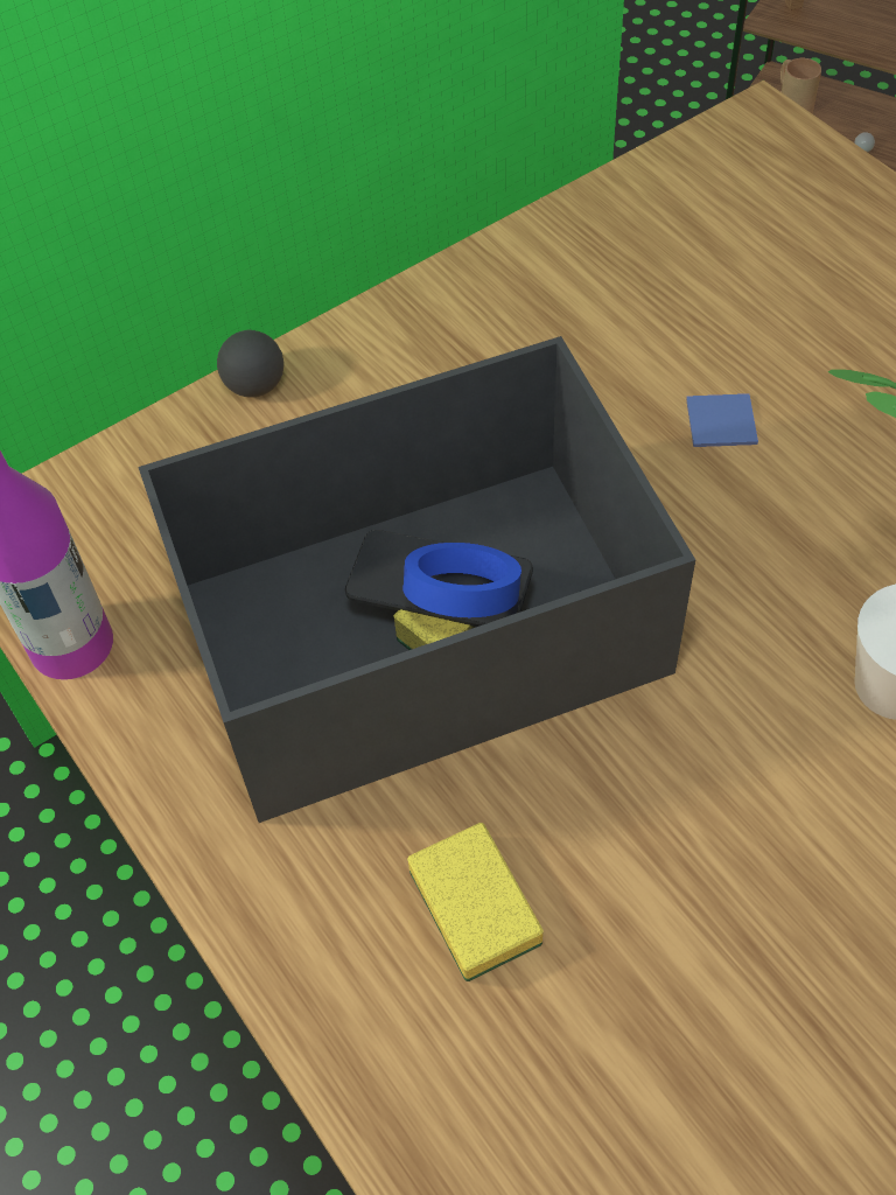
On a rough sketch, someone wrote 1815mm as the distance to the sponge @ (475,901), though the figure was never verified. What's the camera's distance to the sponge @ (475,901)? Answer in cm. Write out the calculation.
Physical span ≈ 10.7 cm
Edges: (444, 839), (507, 962)
Span in pixels = √((507 − 444)² + (962 − 839)²) = 138 px
Focal length ≈ 1410 px
Distance from the camera = focal length × physical span ÷ span in pixels = 1410 × 10.7 ÷ 138 = 109.3 cm
